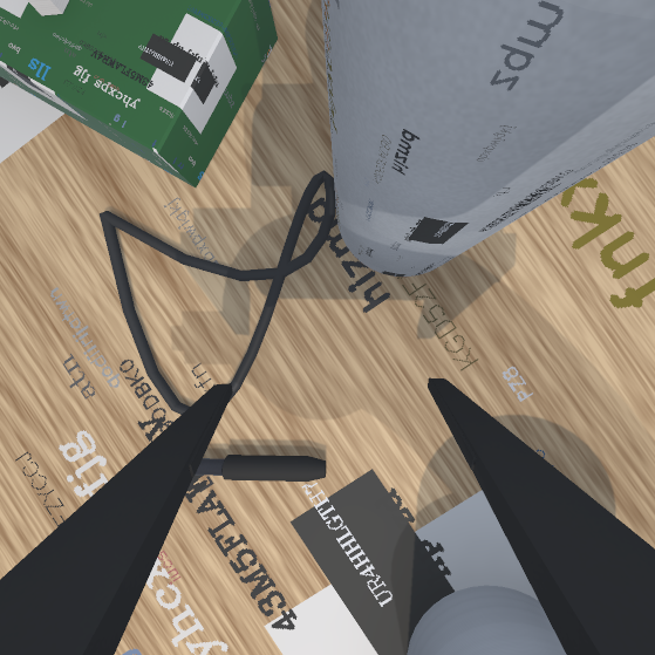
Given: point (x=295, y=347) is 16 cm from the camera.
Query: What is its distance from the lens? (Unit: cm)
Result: 16 cm.
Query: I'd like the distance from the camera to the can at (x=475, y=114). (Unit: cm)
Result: Roughly 3.8 cm.
